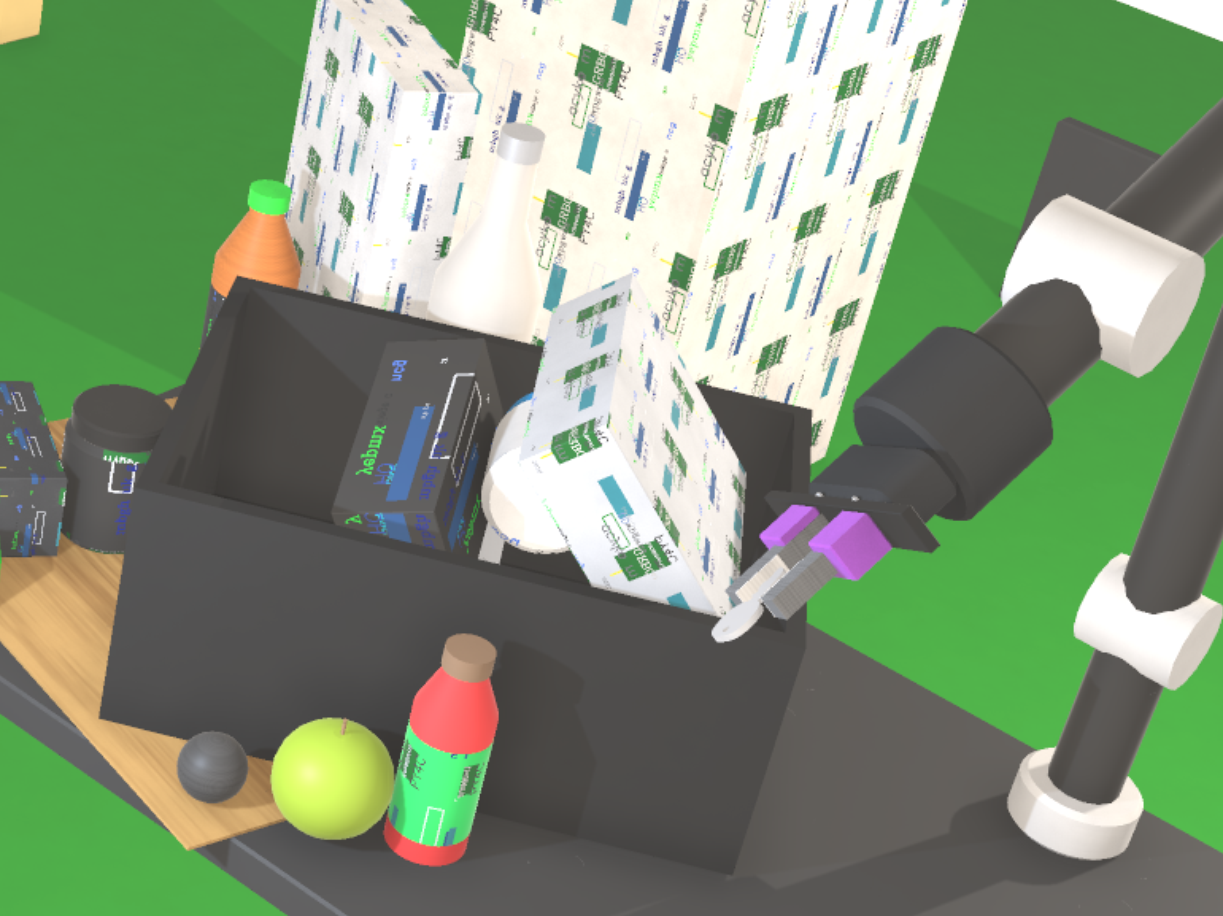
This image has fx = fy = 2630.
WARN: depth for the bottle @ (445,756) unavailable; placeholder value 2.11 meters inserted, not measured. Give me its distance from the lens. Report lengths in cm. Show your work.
Physical size ≈ 5.0 cm
Endpoints: (405, 739), (488, 760)
Apparent size = √((488 - 405)² + (760 - 739)²) = 86 px
Depth = focal length · physical size / apparent size = 2630 · 5.0 / 86 = 152.9 cm
